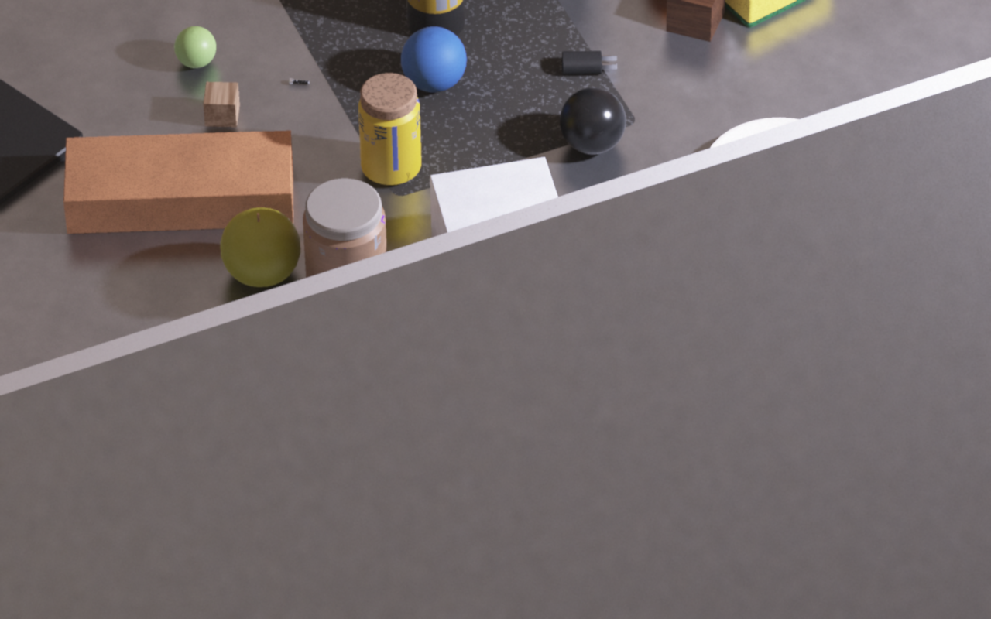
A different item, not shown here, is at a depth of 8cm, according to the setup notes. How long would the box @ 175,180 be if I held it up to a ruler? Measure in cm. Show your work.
Distance ~ 419.3 cm
Opposite edges: (64, 185), (292, 178)
Apparent size = sqrt((292 - 64)**2 + (185 - 178)**2) = 228 px
Focal length ~ 4250 px
Physical size = distance * apparent size / focal length = 419.3 * 228 / 4250 = 22.5 cm
